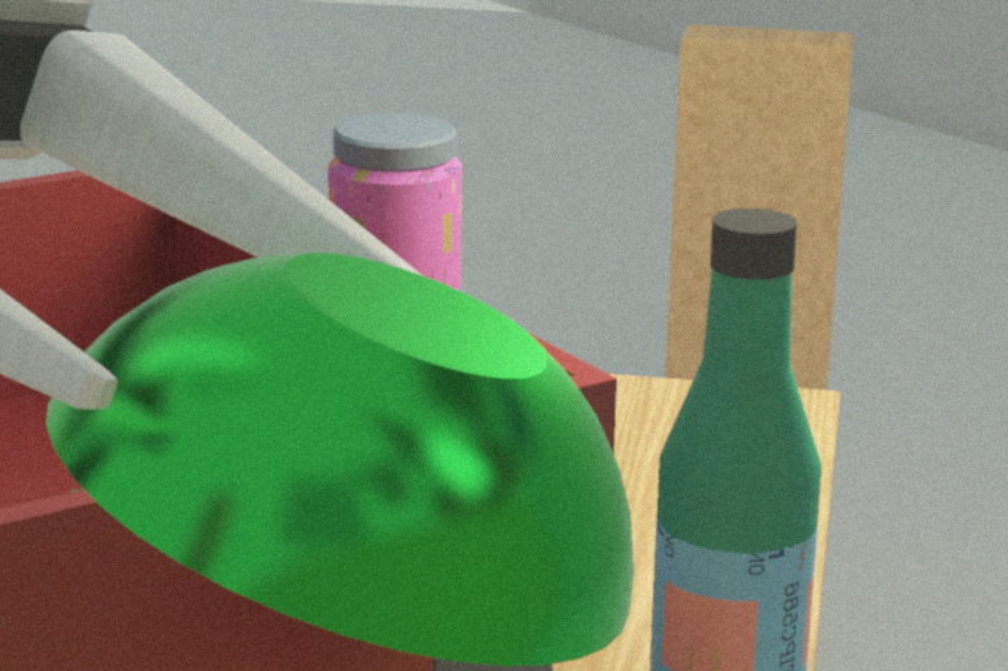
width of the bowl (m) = 0.077
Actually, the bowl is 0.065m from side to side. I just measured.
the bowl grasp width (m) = 0.065
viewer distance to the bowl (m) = 0.246
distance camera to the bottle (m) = 0.726
